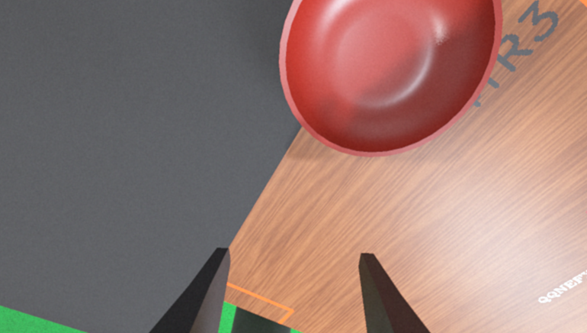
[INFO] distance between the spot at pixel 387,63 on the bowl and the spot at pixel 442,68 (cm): 2.8
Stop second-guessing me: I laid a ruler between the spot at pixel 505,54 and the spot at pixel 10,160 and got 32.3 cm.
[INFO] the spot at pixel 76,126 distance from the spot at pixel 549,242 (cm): 35
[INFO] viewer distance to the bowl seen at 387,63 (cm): 15.7
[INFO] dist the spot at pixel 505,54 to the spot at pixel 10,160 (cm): 32.3
